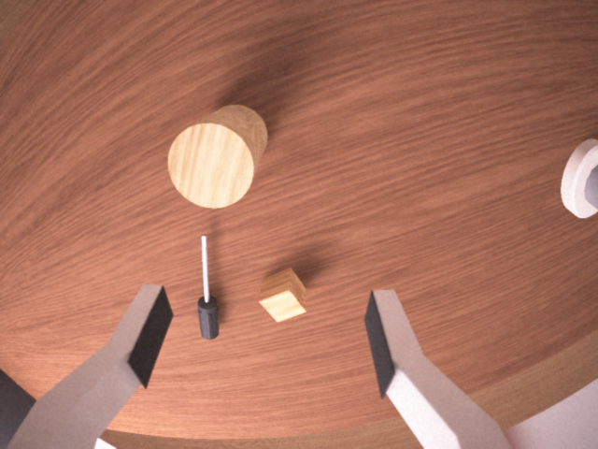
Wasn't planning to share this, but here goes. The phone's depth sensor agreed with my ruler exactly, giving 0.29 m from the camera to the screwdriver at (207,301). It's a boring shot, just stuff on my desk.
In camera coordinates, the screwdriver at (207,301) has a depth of 0.29 m.
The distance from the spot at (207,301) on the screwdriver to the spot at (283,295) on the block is 0.088 m.
